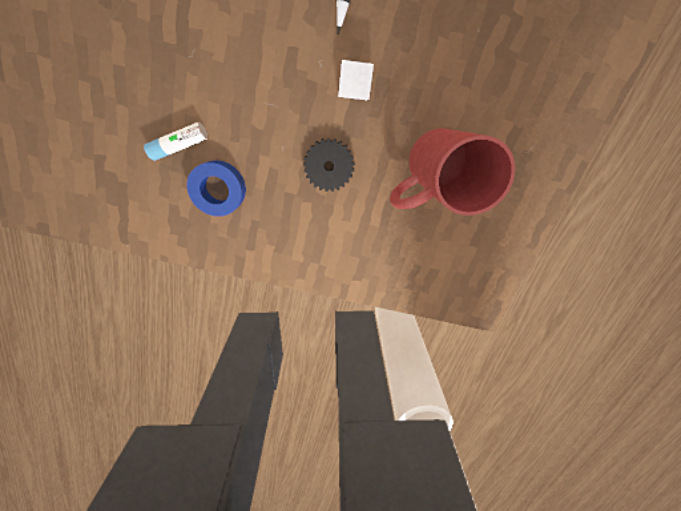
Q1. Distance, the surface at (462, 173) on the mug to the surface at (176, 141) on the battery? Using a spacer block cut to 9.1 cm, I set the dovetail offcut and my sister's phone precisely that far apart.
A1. 31.1 cm

